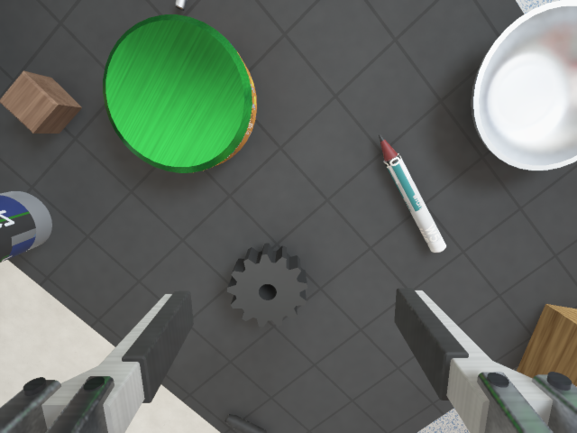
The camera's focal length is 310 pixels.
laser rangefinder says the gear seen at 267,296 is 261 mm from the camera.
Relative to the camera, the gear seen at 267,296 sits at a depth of 261 mm.
